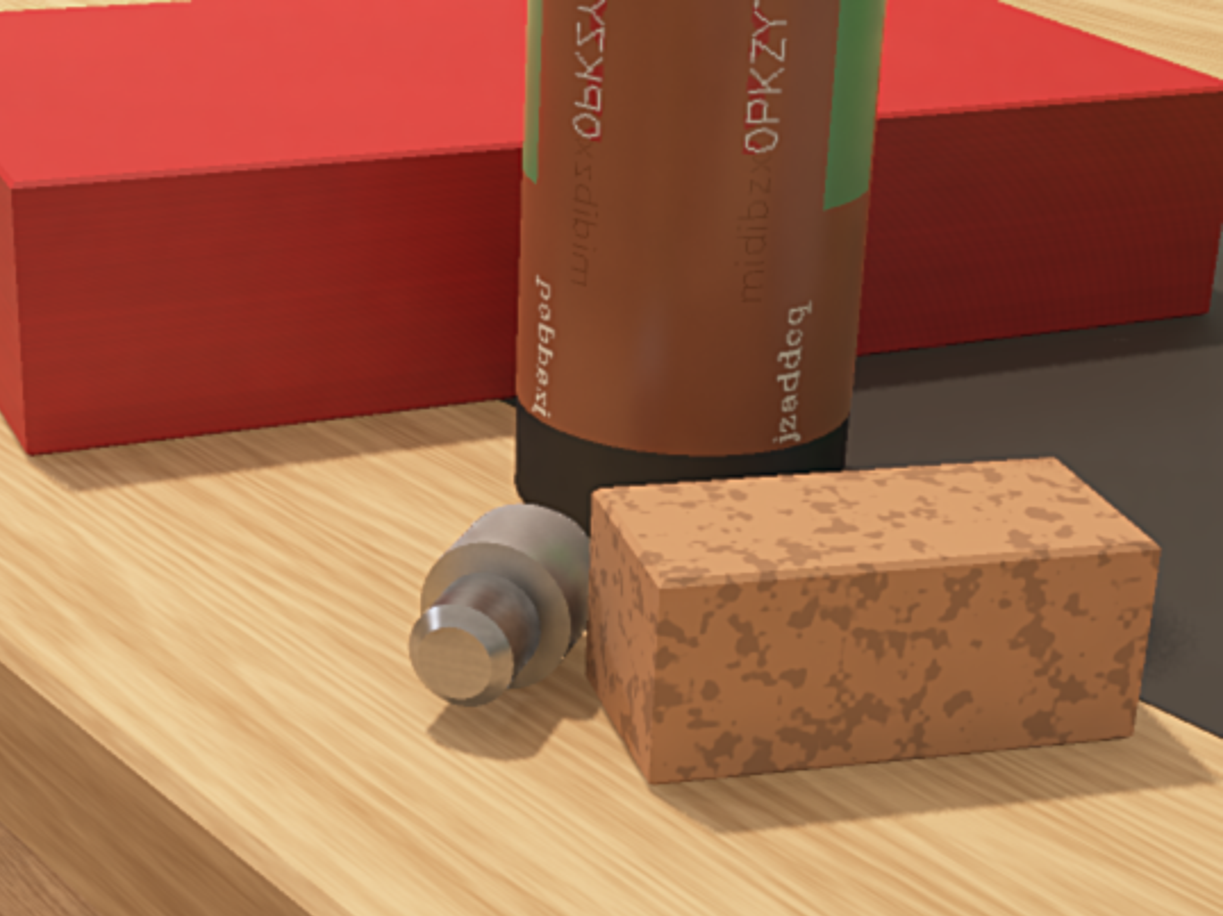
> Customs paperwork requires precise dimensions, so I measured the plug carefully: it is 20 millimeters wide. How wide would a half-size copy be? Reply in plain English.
It works out to 10 millimeters.
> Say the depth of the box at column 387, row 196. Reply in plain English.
The camera is 379 millimeters from the box at column 387, row 196.
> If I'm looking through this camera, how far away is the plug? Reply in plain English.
That's 293 millimeters.
